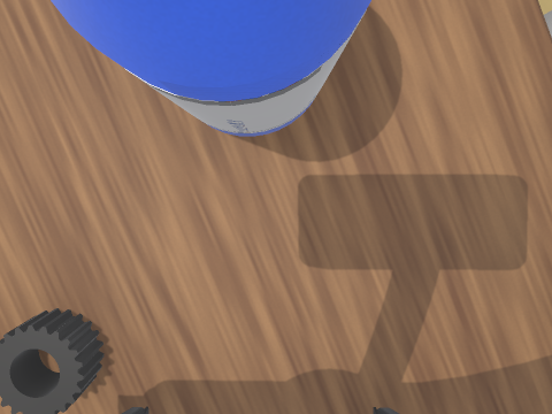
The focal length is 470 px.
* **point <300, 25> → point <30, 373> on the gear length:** 6.4 inches
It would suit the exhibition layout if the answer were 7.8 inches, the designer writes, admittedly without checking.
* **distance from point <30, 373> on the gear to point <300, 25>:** 6.4 inches
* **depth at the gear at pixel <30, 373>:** 6.6 inches
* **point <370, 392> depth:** 7 inches
